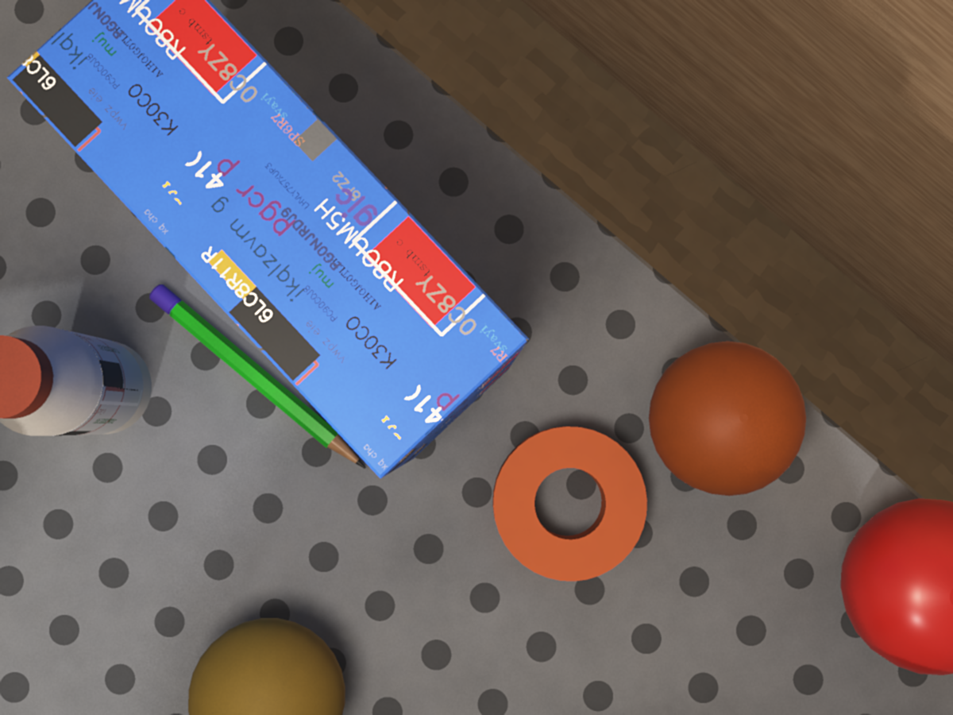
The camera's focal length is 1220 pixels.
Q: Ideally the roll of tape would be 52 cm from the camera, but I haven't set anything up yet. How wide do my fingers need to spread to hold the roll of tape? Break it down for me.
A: Depth ~ 54.4 cm
Opposite edges: (501, 537), (637, 469)
Span in pixels = sqrt((637 - 501)**2 + (537 - 469)**2) = 152 px
Physical span = depth * span in pixels / focal length = 54.4 * 152 / 1220 = 6.8 cm
